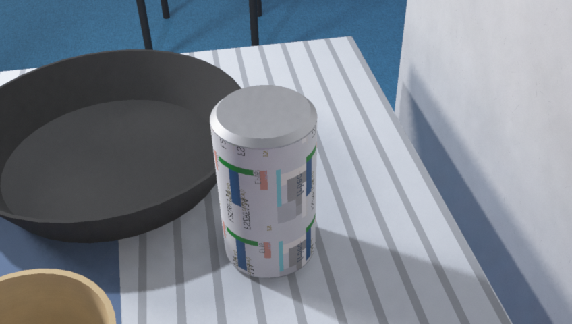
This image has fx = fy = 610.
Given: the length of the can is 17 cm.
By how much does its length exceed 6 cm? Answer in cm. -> 11 cm
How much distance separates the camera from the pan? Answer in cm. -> 70.1 cm
